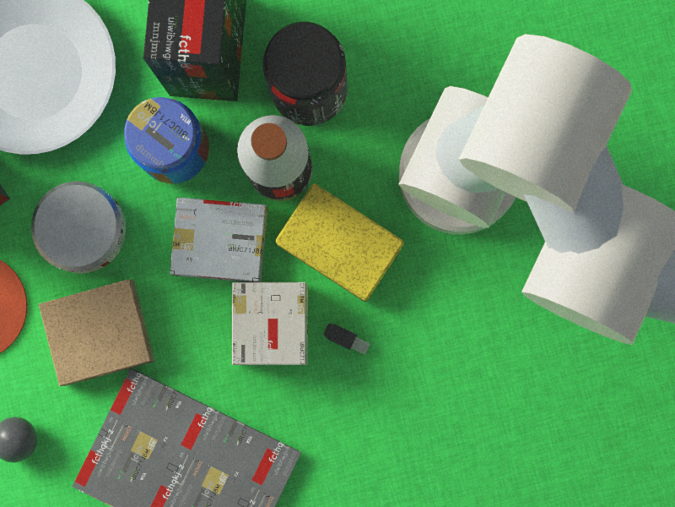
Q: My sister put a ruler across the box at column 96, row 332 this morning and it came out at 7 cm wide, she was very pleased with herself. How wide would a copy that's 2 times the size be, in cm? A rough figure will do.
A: That comes to 14 cm.
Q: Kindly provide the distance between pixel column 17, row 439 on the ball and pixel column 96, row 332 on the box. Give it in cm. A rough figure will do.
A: 9 cm
